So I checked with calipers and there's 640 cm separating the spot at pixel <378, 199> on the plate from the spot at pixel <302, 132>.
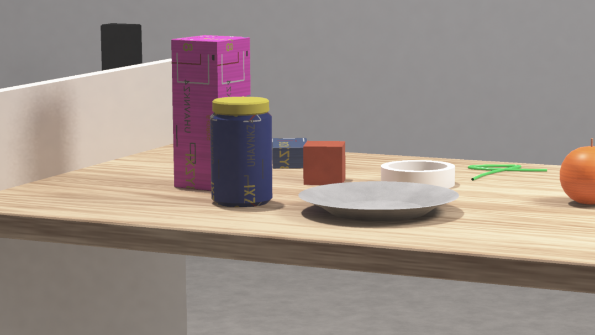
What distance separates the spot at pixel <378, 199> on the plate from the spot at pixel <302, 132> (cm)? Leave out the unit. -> 640
